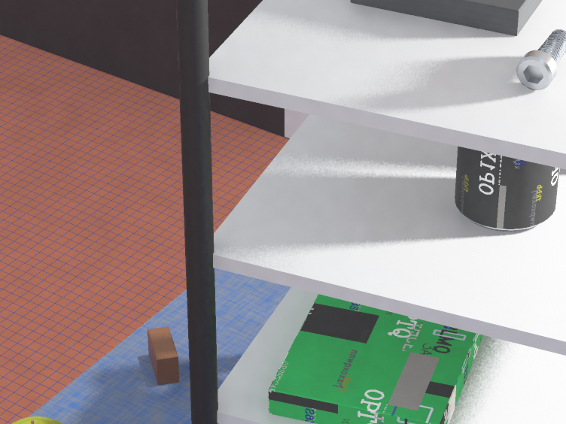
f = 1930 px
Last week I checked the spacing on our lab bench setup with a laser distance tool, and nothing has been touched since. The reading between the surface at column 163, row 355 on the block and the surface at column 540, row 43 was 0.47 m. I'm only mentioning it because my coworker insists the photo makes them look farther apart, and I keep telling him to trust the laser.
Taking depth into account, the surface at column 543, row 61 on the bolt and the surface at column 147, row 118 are 1.86 m apart.
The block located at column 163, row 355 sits 1.5 m from the camera.
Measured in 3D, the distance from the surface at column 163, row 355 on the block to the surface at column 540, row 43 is 0.47 m.
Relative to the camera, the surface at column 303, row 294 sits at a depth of 1.38 m.
